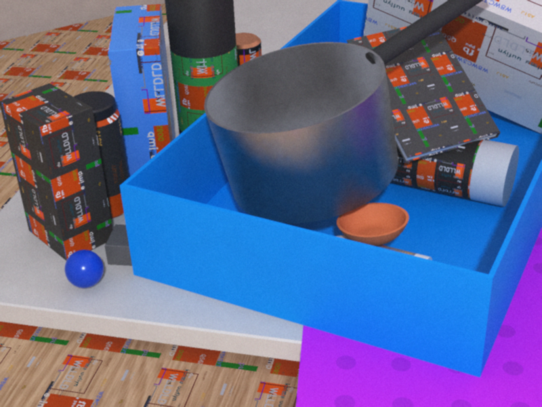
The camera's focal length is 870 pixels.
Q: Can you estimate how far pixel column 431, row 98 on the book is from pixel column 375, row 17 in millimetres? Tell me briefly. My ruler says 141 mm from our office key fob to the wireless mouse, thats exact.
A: 190 mm or so.
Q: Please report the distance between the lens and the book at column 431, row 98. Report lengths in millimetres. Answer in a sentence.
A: The book at column 431, row 98 sits about 1079 mm away.
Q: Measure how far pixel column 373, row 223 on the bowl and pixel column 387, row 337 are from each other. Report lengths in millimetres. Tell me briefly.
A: Looks like 152 mm.
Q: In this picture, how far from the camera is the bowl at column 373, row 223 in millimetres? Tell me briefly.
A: Maybe 970 mm.
